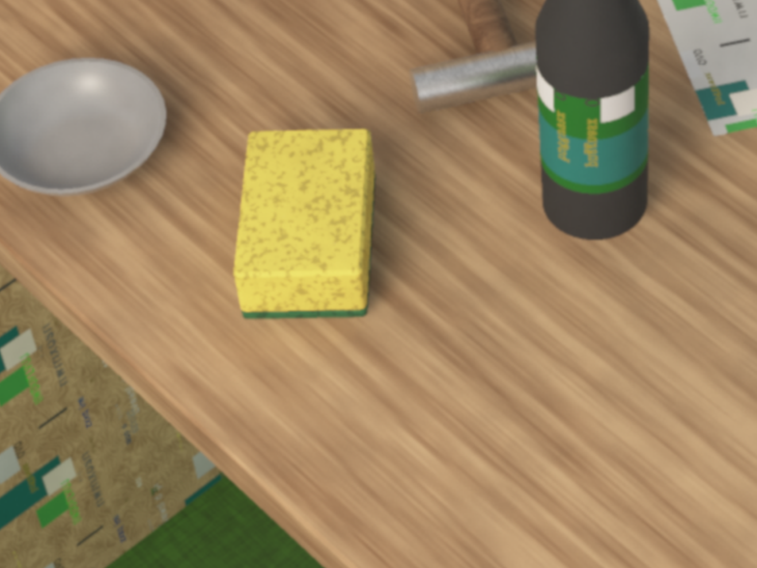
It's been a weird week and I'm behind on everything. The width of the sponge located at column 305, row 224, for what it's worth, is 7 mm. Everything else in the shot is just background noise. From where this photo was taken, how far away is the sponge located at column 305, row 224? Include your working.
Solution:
7 mm can't be right, so I'll go by the picture.
Physical size ≈ 7.2 cm
Opposite edges: (239, 224), (371, 224)
Apparent size = 371 - 239 = 132 px
Focal length ≈ 2360 px
Depth = focal length × physical size / apparent size = 2360 × 7.2 / 132 = 128.7 cm
